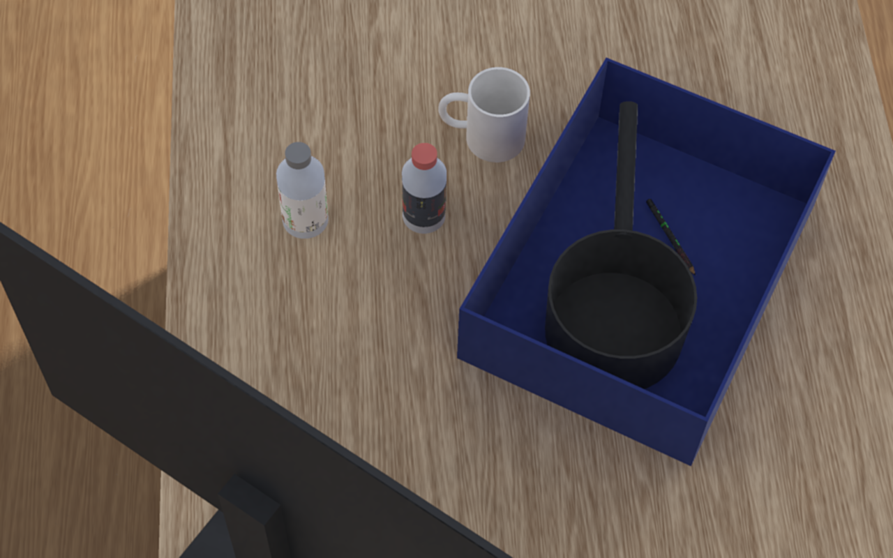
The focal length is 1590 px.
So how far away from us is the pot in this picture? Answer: roughly 1.93 meters
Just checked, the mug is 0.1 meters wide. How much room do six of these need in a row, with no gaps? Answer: 0.6 meters
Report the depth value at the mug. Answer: roughly 1.96 meters
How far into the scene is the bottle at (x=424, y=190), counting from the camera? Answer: roughly 1.83 meters
